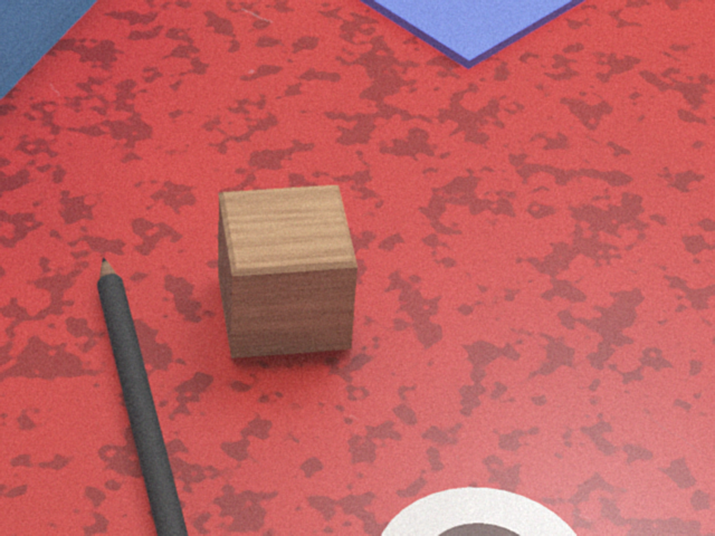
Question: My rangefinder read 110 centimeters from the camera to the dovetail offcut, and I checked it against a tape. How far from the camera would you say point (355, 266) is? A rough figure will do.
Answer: 57 centimeters

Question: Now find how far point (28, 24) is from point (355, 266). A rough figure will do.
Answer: 17 centimeters

